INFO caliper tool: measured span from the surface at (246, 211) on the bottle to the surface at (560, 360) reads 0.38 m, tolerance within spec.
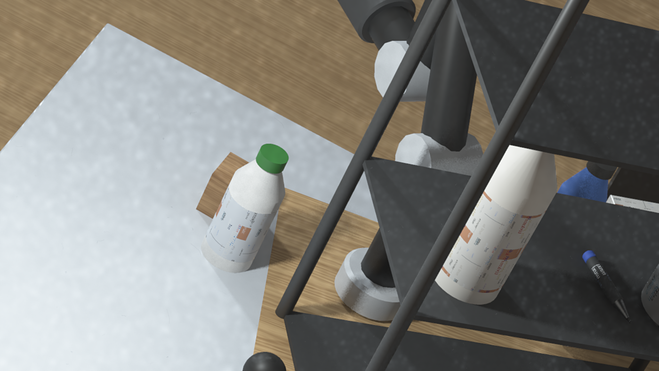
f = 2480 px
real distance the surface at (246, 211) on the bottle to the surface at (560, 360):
0.38 m
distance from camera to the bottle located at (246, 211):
2.44 m
